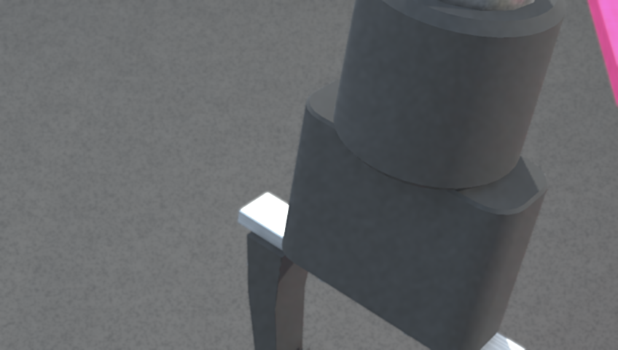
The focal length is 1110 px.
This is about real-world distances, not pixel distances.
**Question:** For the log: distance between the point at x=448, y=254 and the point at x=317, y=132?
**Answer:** Roughly 54 millimetres.

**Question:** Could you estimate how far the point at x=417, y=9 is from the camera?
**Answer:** Roughly 284 millimetres.

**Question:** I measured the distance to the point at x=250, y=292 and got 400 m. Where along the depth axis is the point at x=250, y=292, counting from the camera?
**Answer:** It looks closer to 402 millimetres, so I'd double-check that 400 m.

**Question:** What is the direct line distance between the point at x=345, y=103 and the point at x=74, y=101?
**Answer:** Roughly 2147 millimetres.

